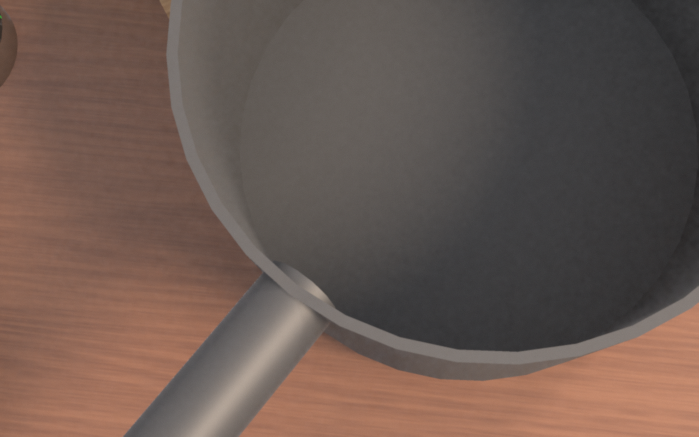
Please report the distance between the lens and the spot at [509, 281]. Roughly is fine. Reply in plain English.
Maybe 34 centimetres.
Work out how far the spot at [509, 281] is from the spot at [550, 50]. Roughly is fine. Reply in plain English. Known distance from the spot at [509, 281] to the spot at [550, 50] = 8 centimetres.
I'll go with the given 8 centimetres.
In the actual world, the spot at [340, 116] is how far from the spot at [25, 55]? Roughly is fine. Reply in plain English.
Straight line: 11 centimetres.
